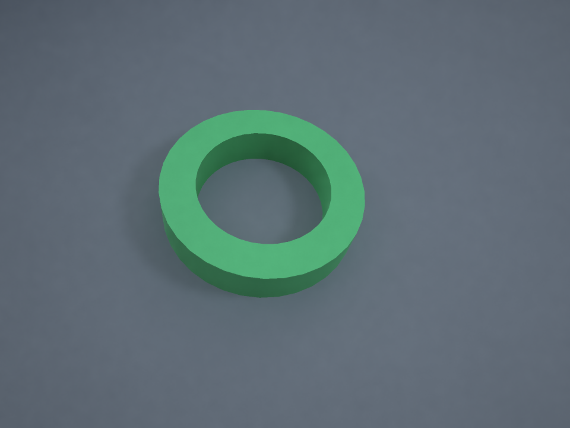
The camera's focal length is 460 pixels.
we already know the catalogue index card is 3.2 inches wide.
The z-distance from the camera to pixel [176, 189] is 9.7 inches.
